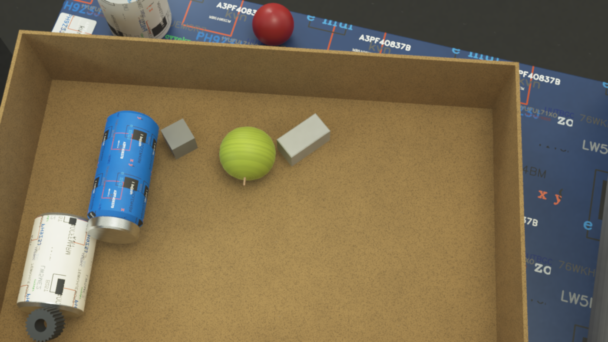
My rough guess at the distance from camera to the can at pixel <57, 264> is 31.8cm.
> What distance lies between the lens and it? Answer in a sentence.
The depth is 85.6cm.
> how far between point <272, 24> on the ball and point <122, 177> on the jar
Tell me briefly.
Around 28.8cm.
